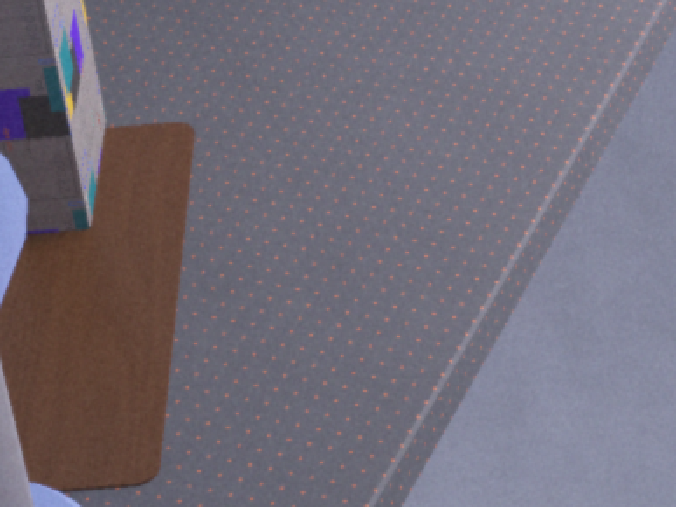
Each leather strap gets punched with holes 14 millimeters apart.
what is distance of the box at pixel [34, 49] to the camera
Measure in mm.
Around 1328 millimeters.

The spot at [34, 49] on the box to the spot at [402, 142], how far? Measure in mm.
Around 205 millimeters.

